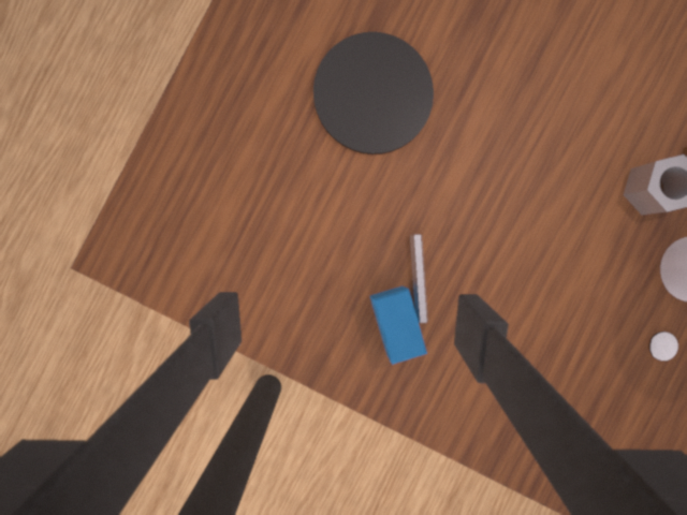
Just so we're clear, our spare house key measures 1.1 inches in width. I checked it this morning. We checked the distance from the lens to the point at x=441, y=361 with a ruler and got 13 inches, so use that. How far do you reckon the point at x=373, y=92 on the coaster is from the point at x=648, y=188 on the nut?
11 inches.

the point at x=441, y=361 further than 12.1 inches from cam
Yes.

